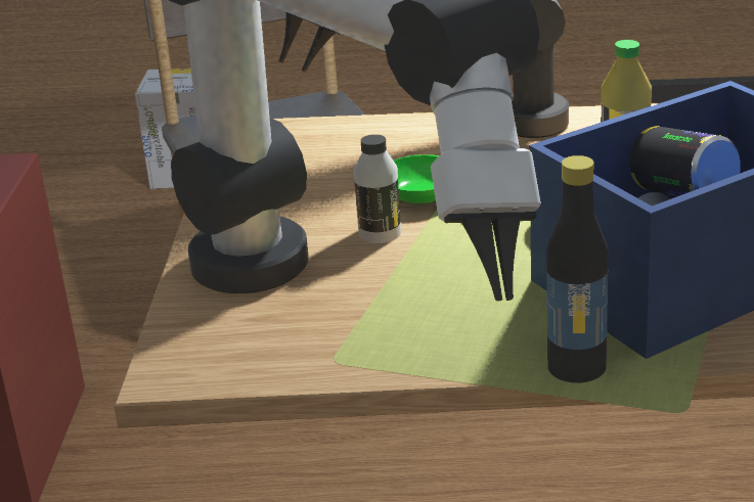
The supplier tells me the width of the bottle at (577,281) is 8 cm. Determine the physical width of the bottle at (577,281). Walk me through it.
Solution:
Actual size ≈ 8.0 cm (given)
Answer: 8.0 cm
